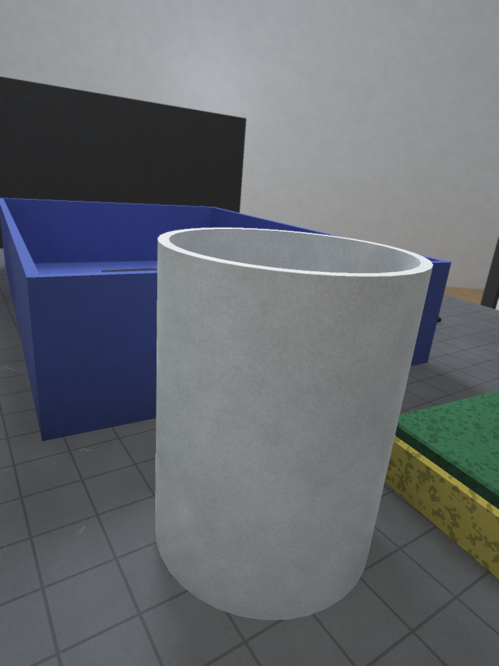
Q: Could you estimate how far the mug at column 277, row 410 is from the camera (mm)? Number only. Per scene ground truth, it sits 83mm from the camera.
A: 83
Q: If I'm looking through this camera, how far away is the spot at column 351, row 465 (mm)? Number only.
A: 91
